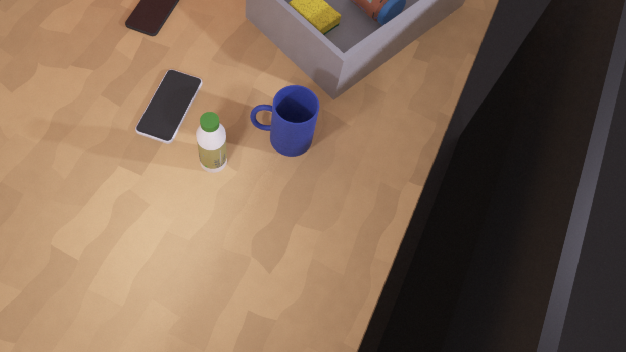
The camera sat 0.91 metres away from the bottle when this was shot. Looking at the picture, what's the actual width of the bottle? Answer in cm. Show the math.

Depth ≈ 91.0 cm (from the question)
Endpoints: (197, 143), (225, 141)
Span in the image = √((225 - 197)² + (143 - 141)²) = 28 px
Focal length ≈ 570 px
Actual span = depth · span in the image / focal length = 91.0 · 28 / 570 = 4.5 cm
